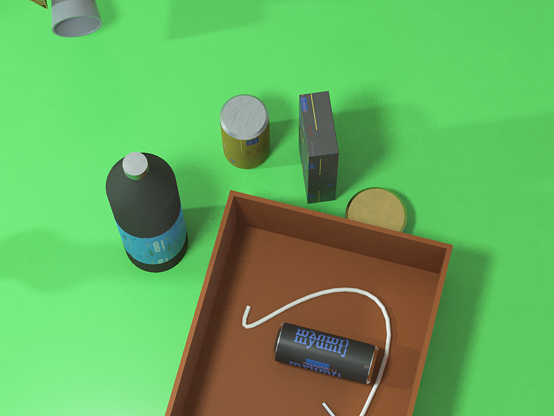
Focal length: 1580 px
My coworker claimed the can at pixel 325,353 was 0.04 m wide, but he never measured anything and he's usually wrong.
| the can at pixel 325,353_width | 0.05 m |
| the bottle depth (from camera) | 1.94 m |
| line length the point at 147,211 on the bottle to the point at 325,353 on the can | 0.32 m |
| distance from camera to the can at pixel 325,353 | 2.07 m |
